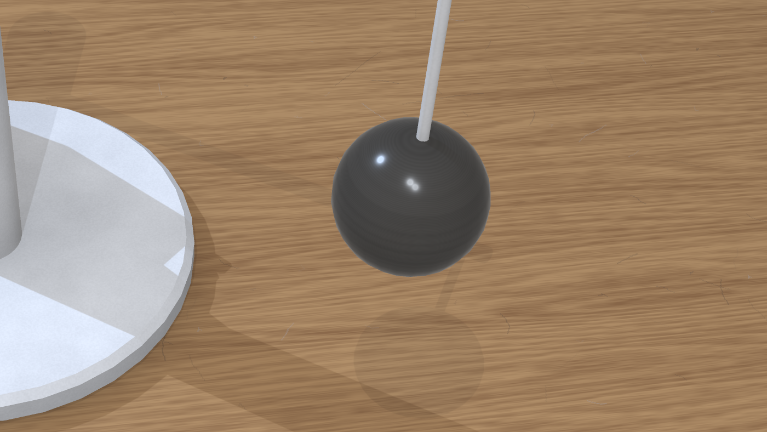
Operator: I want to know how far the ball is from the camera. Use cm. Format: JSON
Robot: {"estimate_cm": 38.7}
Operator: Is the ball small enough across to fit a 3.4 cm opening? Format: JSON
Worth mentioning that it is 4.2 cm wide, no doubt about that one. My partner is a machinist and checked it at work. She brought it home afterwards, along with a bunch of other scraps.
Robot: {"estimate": false}
